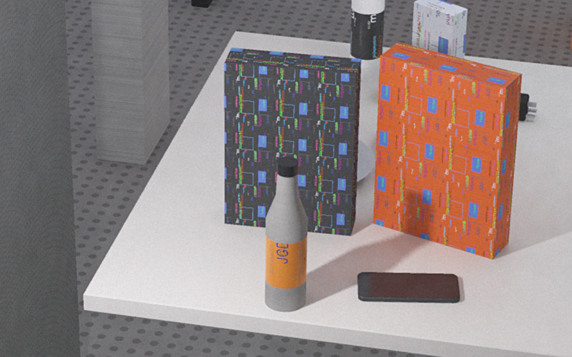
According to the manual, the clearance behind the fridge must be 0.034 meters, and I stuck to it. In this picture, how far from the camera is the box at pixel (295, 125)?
About 2.91 meters.

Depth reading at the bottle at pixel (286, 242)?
About 2.74 meters.

